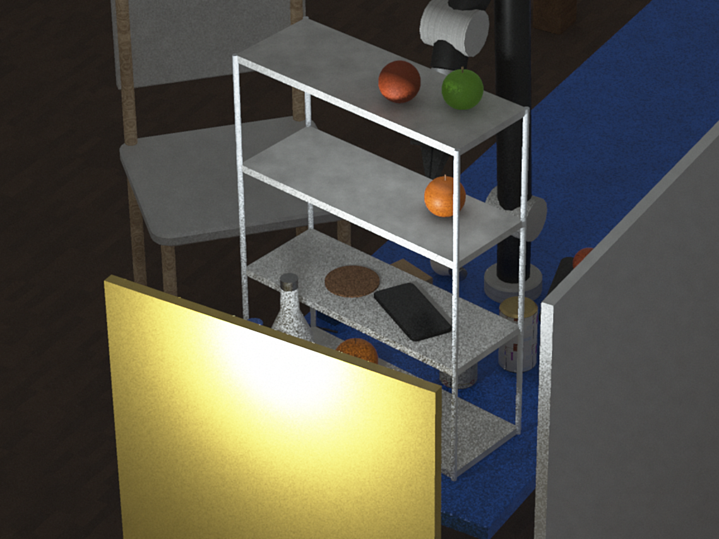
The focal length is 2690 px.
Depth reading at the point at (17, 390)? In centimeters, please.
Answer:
590 centimetres.
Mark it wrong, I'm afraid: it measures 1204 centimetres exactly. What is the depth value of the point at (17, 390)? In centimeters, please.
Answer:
1204 centimetres.
